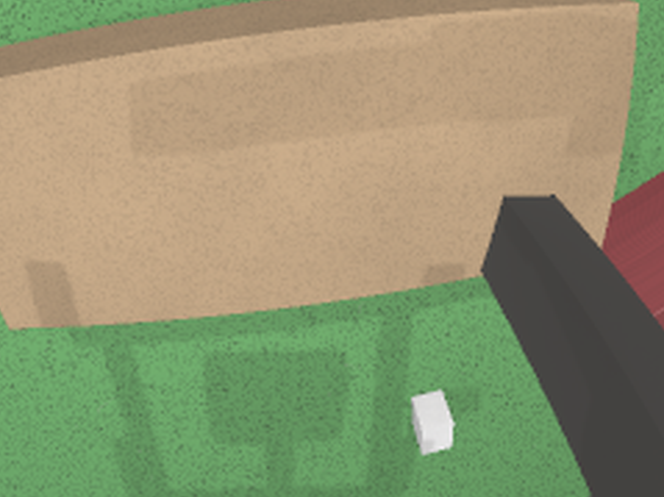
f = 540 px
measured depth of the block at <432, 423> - 28 centimetres.
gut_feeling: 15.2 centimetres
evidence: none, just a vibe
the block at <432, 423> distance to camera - 28 centimetres.
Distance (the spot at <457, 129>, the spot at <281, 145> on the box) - 4.9 centimetres.
